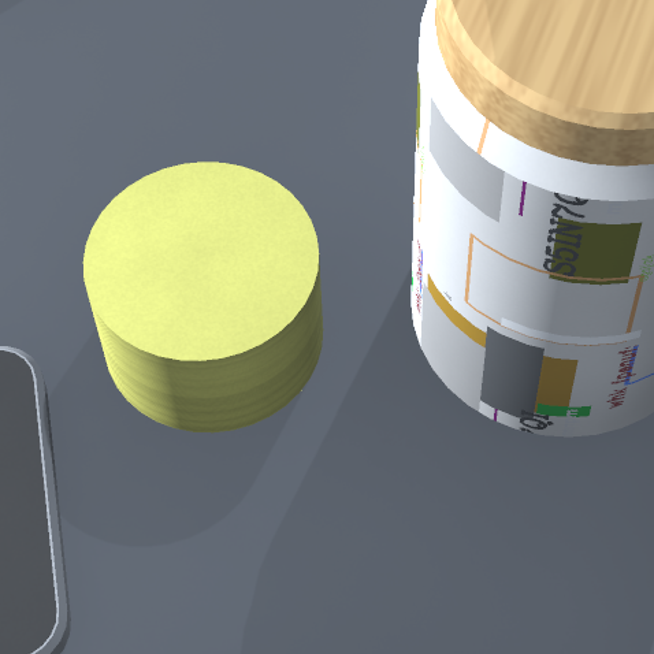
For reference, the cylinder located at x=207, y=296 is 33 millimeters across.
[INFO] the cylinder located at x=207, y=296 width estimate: 33 millimeters
